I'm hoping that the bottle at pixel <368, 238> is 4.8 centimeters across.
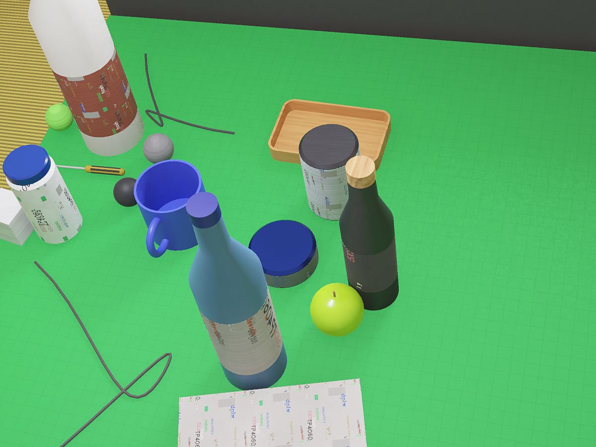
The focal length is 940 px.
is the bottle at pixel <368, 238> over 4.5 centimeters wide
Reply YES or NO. YES.
